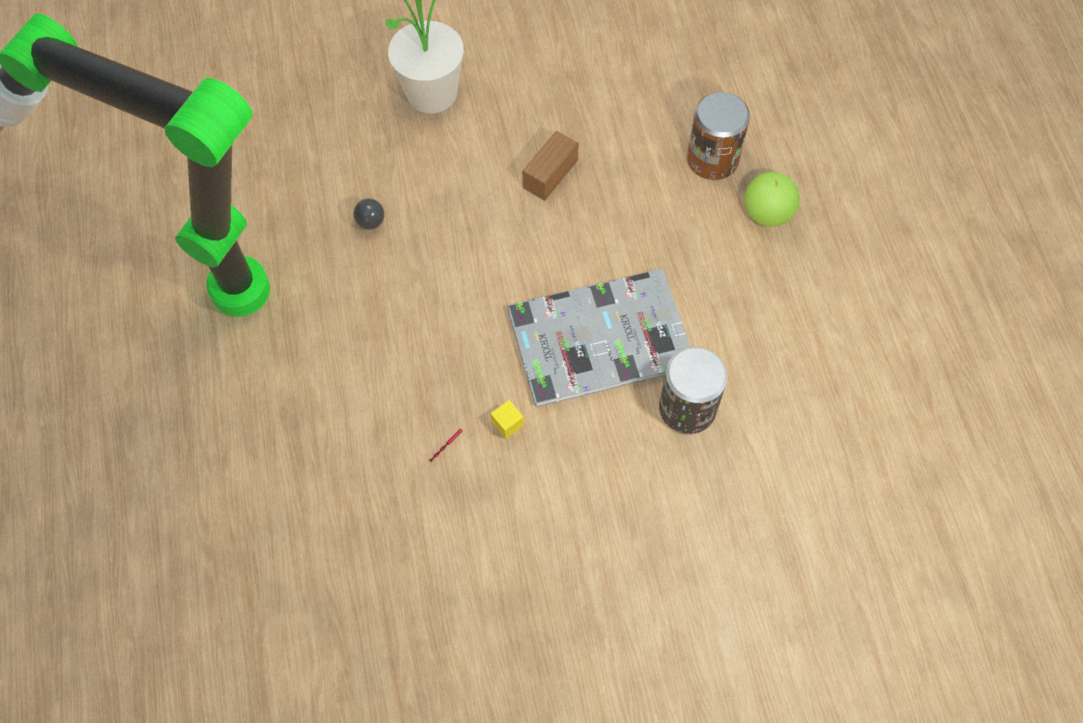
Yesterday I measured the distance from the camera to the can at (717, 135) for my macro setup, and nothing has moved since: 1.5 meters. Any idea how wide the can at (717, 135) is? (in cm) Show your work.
Distance from the camera ≈ 150.0 cm (given)
Edges: (691, 130), (743, 141)
Span in pixels = √((743 − 691)² + (141 − 130)²) = 53 px
Focal length ≈ 1190 px
Real span = distance from the camera × span in pixels / focal length = 150.0 × 53 / 1190 = 6.7 cm
